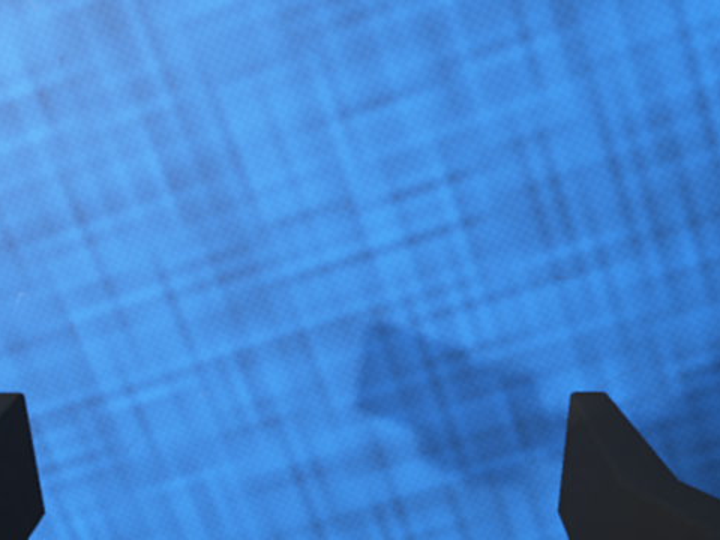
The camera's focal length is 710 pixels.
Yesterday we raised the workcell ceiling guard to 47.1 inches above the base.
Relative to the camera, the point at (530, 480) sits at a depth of 7.2 inches.
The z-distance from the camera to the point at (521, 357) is 6.9 inches.
